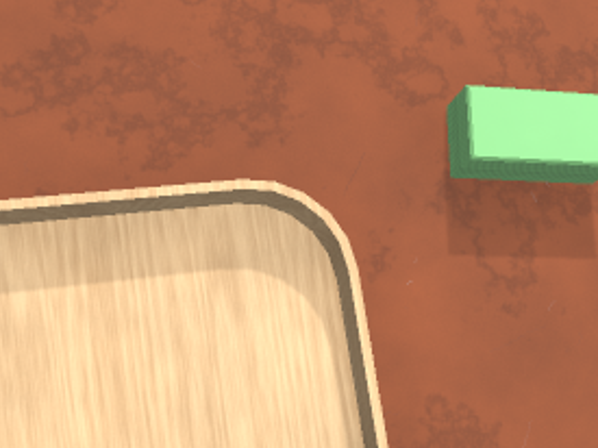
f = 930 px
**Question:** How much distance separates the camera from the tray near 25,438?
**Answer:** About 36.1 centimeters.

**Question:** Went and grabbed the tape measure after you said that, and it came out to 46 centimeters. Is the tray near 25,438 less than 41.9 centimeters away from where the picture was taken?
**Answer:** Nope

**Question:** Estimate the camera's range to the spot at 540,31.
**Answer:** It's 58.6 centimeters away.

